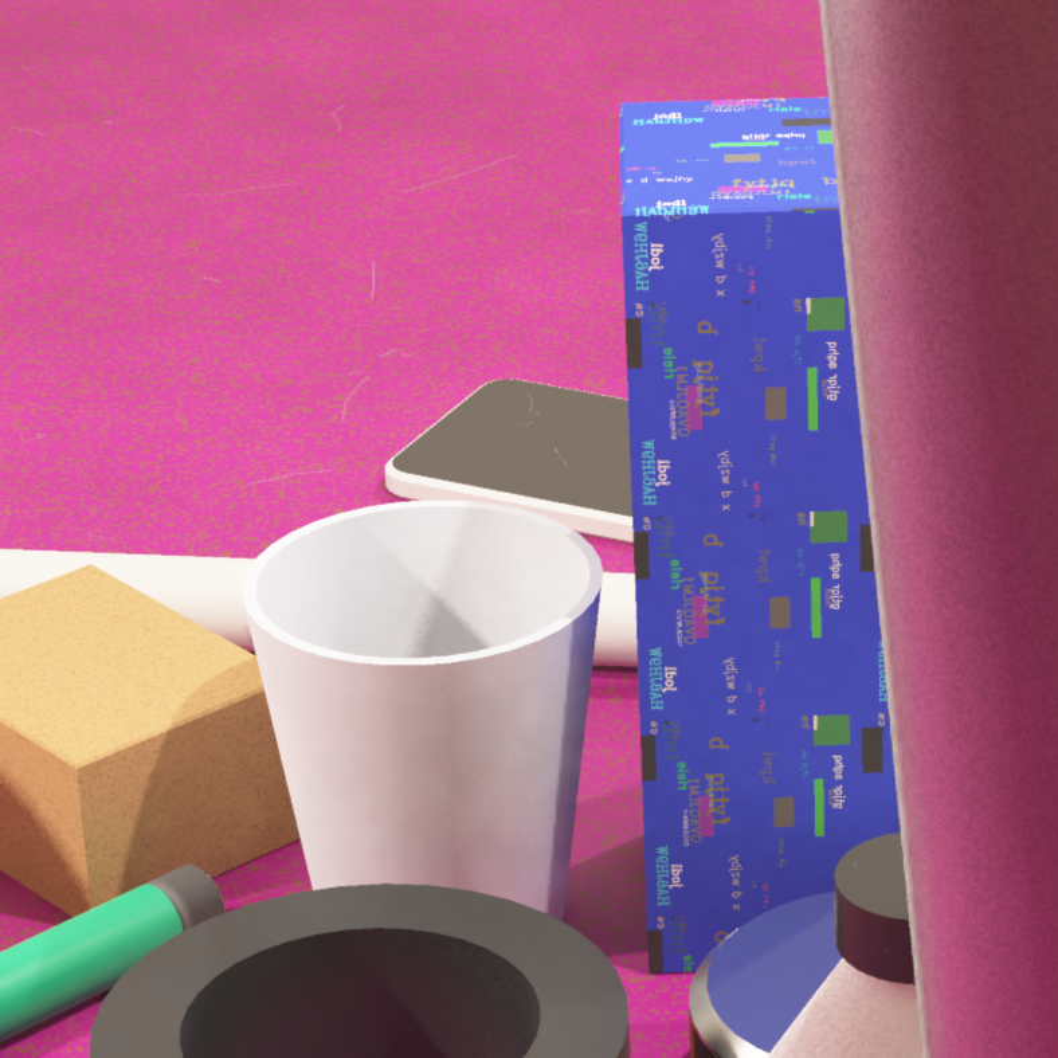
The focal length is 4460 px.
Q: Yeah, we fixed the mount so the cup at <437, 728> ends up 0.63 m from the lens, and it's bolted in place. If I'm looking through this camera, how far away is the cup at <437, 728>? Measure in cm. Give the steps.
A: Distance = 63.0 cm (from the question)
So the depth is 63.0 cm.
